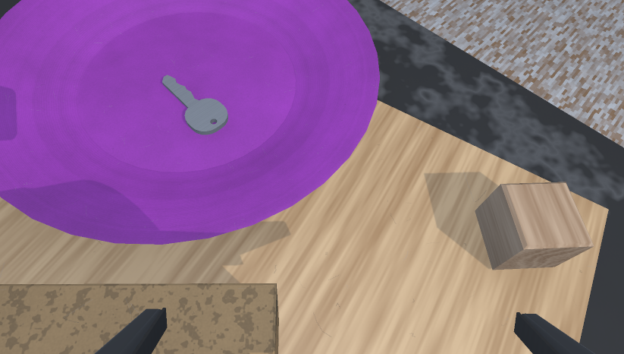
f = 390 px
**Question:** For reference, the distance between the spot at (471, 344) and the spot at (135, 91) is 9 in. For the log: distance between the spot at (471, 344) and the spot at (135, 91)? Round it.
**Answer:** 9 in

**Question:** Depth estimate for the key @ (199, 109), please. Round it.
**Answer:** 9 in

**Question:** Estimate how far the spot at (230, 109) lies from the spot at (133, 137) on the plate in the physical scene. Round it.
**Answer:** 2 in

